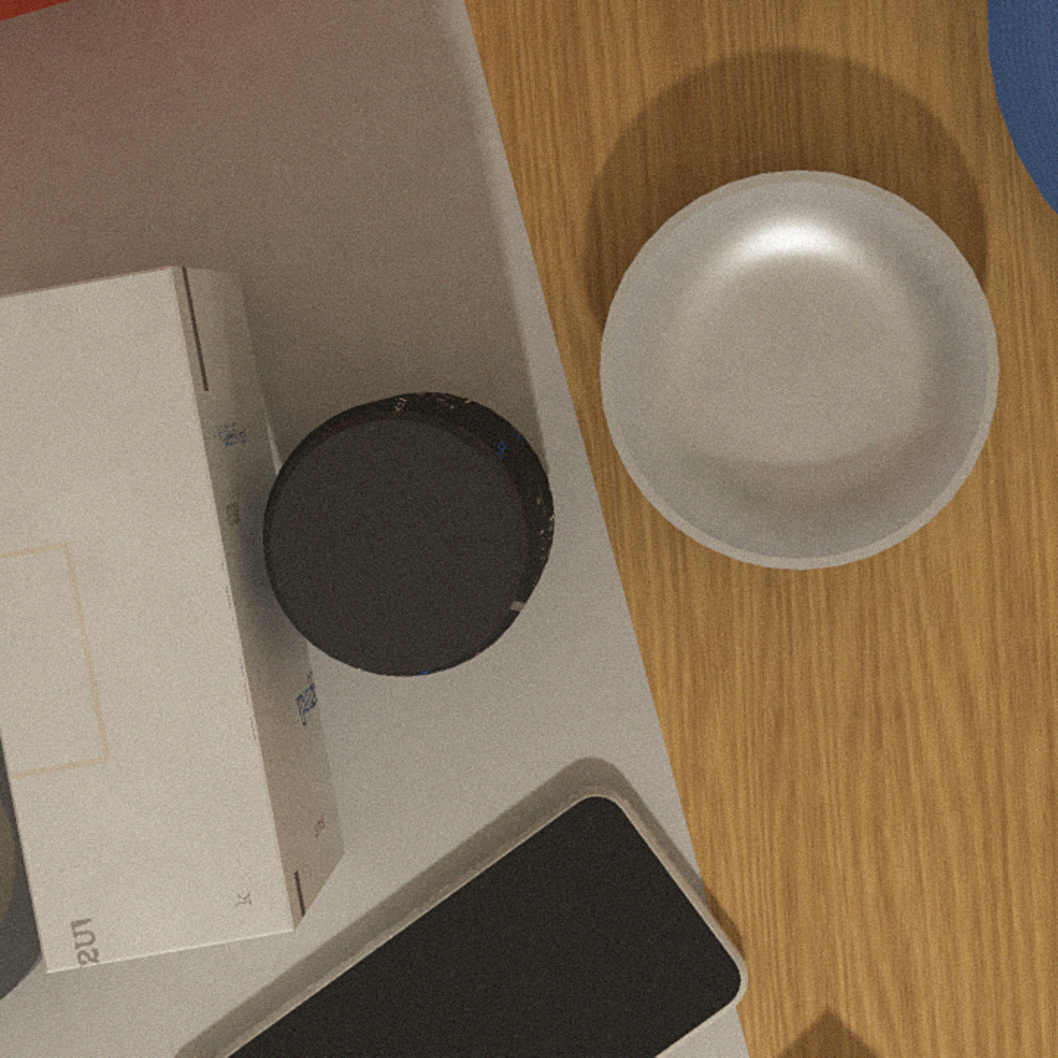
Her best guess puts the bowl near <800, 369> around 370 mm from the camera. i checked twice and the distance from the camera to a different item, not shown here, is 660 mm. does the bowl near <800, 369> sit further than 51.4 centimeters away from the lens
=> Yes
